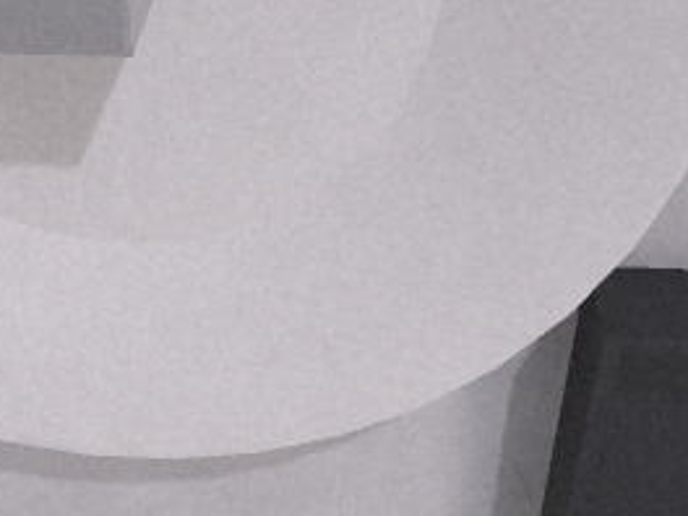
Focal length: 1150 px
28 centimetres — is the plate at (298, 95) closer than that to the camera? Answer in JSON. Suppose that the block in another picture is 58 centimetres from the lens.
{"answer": true}
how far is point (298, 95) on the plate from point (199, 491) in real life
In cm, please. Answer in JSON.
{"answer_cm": 13.3}
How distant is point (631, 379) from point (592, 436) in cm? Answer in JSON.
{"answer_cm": 2.4}
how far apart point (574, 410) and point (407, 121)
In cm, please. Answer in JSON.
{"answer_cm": 8.6}
